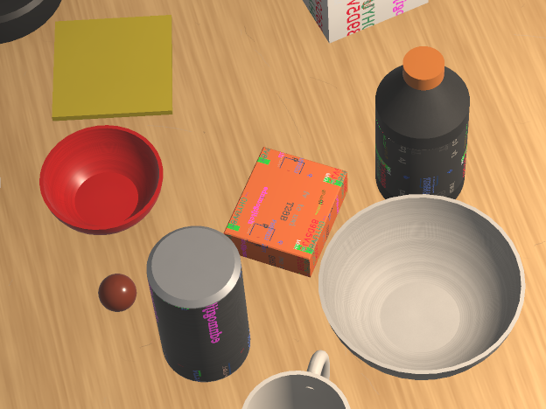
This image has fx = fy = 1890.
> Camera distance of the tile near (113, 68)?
Around 1.55 metres.
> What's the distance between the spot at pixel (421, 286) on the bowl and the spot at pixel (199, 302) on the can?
Around 0.21 metres, point to point.
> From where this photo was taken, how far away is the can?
Somewhere near 1.29 metres.
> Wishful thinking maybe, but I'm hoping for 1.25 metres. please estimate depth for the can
About 1.29 metres.
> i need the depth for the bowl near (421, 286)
I'd estimate 1.42 metres.
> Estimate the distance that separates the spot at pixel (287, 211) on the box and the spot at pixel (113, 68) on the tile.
~0.21 metres
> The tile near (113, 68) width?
Somewhere near 0.1 metres.
